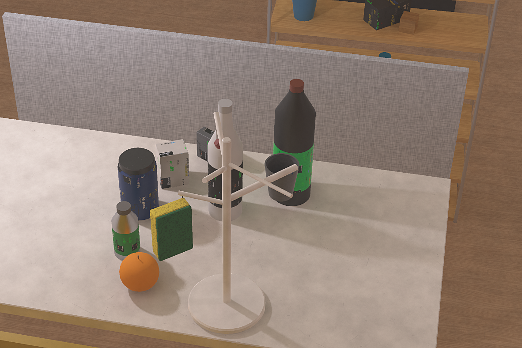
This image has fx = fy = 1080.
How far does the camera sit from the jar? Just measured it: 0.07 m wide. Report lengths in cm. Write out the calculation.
Actual span: about 7.0 cm (your figure)
Edges: (119, 185), (157, 182)
Apparent span = sqrt((157 - 119)^2 + (185 - 182)^2) = 38 px
Depth = focal length * actual span / apparent span = 1080 * 7.0 / 38 = 198.9 cm
